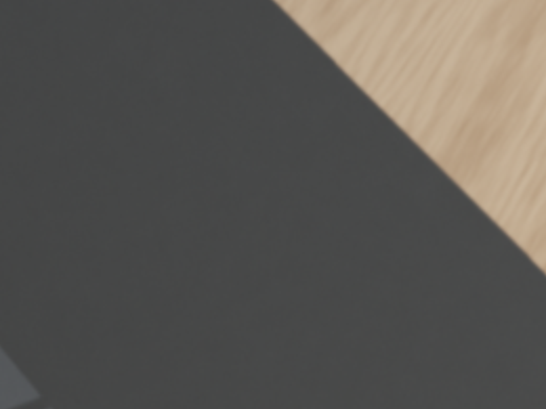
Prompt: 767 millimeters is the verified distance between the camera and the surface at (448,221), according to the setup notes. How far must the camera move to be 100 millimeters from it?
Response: 667 millimeters

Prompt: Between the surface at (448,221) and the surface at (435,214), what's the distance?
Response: about 3 millimeters

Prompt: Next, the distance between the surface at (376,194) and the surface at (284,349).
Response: about 47 millimeters

